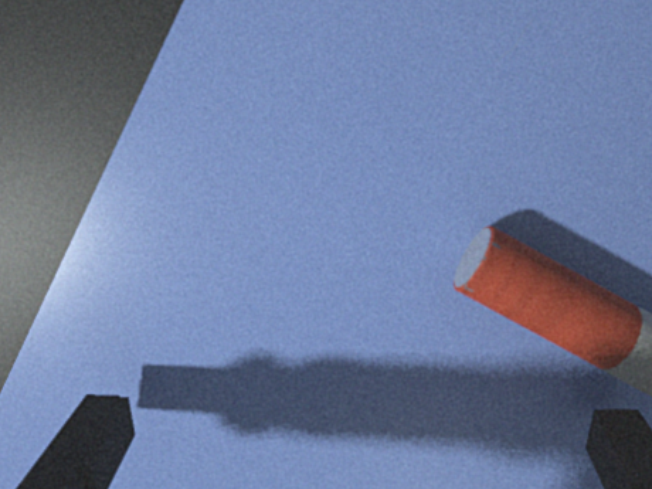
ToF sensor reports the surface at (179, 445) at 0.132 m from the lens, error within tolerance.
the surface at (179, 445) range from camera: 0.132 m
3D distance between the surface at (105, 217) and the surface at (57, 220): 0.011 m
